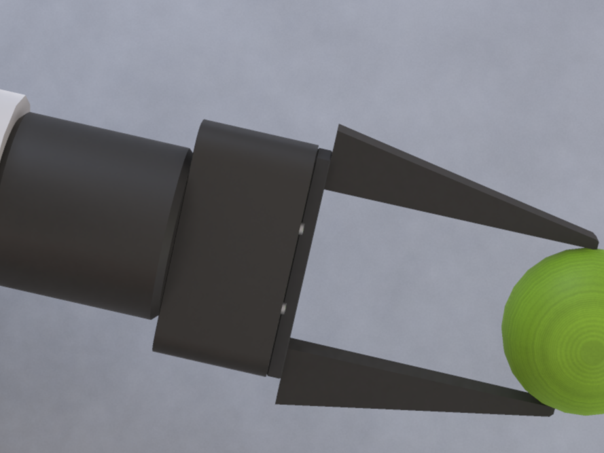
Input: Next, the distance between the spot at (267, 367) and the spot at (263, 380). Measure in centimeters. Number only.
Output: 13.3
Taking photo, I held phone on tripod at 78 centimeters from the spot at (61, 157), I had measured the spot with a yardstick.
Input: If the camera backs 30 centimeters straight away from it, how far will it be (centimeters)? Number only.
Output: 108
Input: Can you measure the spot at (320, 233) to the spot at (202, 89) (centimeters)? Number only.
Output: 9.5
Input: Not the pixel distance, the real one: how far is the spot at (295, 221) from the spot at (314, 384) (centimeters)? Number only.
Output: 7.1
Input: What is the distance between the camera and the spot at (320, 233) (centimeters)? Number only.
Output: 96.6
